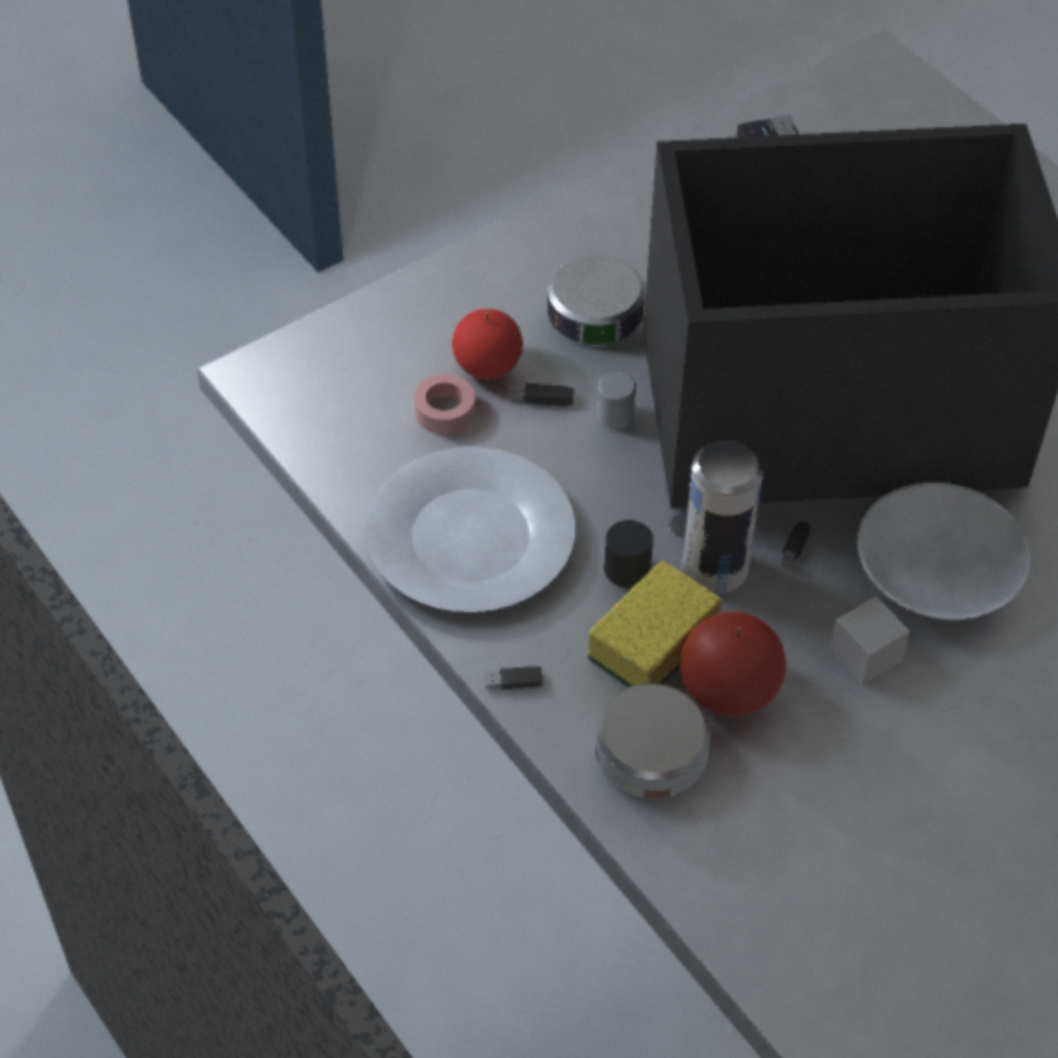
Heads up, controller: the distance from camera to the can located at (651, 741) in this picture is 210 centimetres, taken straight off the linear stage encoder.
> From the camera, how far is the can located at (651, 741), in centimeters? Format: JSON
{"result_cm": 210}
